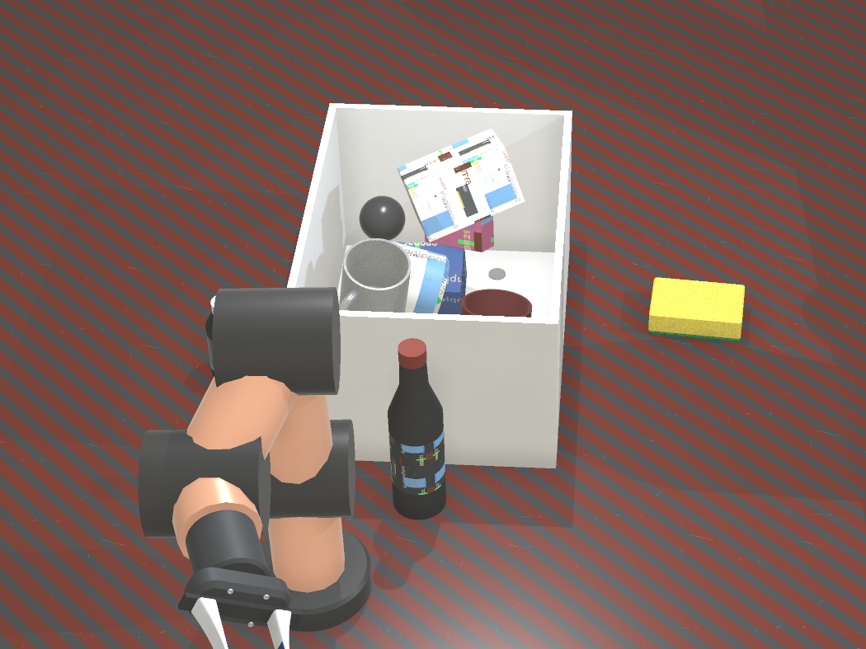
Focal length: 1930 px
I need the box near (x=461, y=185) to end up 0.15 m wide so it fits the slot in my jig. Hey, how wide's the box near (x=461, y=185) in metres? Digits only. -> 0.12
